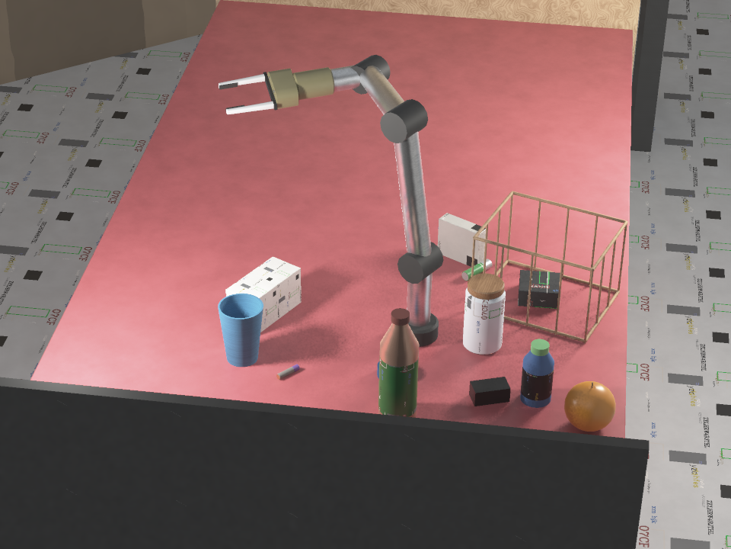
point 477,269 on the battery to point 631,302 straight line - 4 feet
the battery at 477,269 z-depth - 10.4 feet
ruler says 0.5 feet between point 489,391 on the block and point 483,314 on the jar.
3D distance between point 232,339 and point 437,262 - 1.3 feet
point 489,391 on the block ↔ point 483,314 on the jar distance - 0.5 feet
